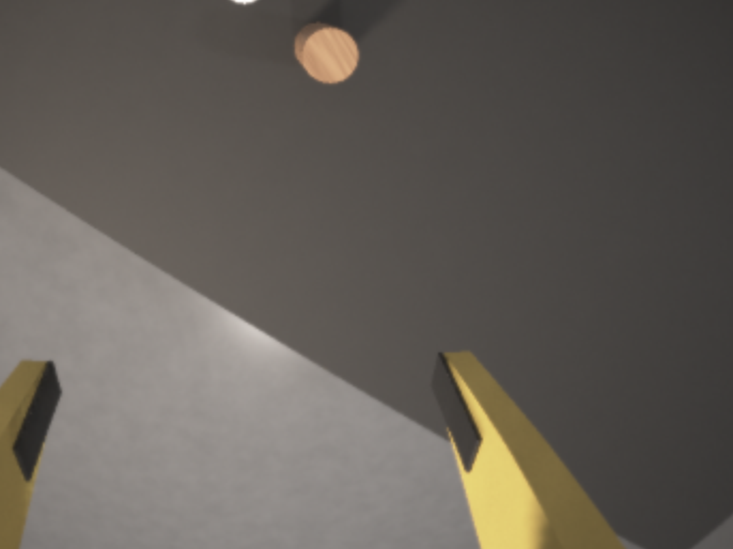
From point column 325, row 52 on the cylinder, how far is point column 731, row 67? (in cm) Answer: Approximately 32.7 cm.
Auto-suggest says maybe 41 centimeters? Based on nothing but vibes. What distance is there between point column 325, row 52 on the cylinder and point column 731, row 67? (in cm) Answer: Approximately 32.7 cm.
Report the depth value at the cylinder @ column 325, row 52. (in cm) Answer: Approximately 25.3 cm.
